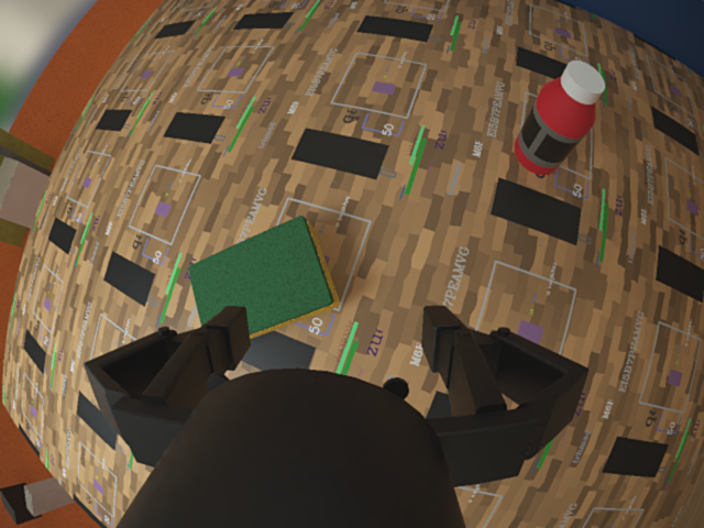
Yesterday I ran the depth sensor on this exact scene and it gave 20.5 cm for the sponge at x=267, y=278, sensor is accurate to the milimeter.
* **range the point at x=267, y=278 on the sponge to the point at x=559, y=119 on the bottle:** 20.8 cm
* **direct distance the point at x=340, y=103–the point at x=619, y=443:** 36.1 cm
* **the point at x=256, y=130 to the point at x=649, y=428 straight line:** 42.1 cm
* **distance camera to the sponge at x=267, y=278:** 20.5 cm
